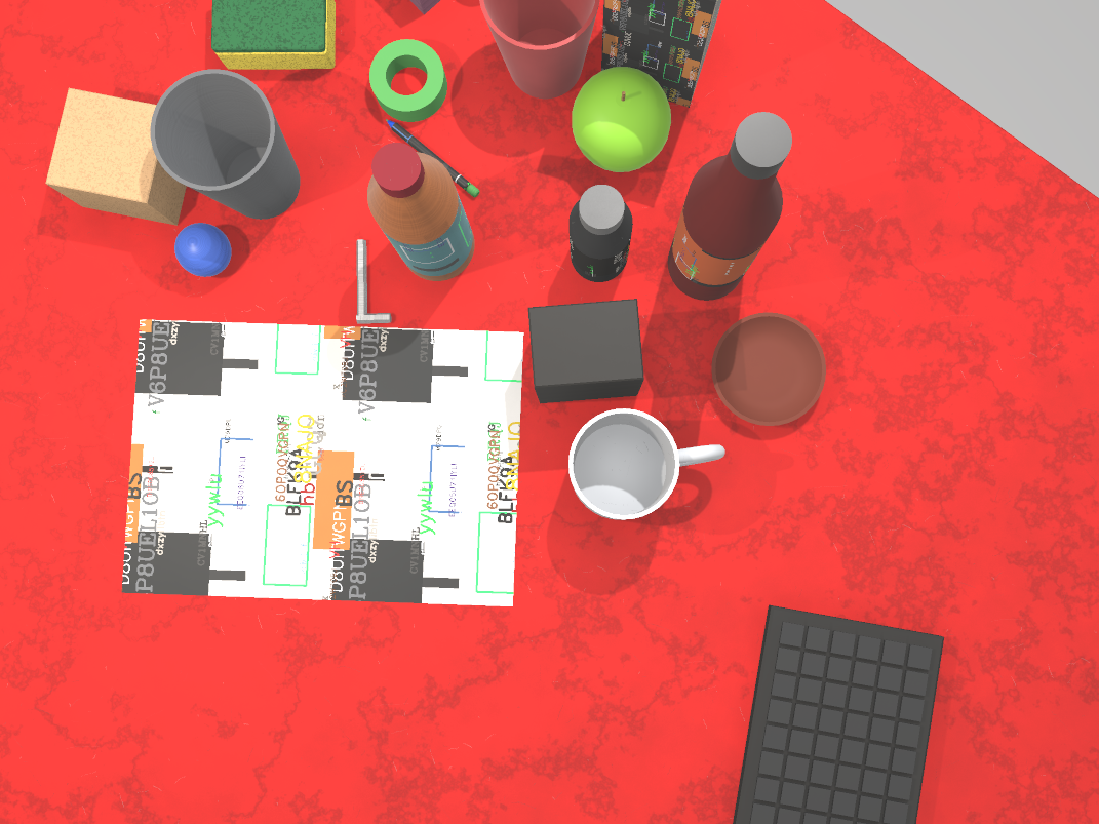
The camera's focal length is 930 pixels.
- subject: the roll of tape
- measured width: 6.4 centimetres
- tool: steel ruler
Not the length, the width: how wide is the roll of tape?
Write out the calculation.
True size = 6.4 cm (your figure)
There's nothing to calculate: the width is 6.4 cm.
